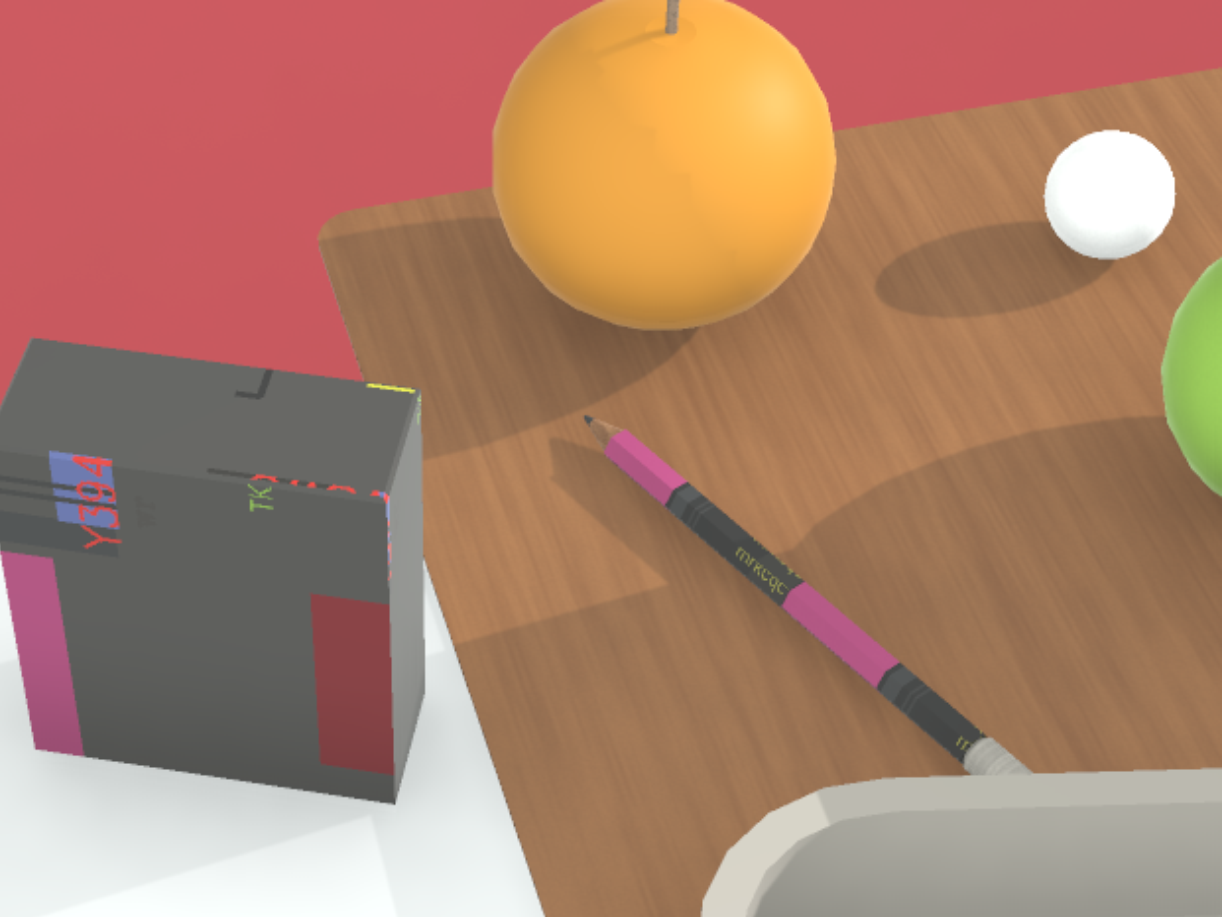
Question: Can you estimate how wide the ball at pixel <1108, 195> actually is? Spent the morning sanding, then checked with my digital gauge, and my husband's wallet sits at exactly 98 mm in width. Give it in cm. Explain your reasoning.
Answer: Distance from the camera ≈ 61.0 cm
Edges: (1045, 194), (1173, 194)
Span in pixels = 1173 - 1045 = 128 px
Focal length ≈ 2750 px
True span = distance from the camera × span in pixels / focal length = 61.0 × 128 / 2750 = 2.8 cm
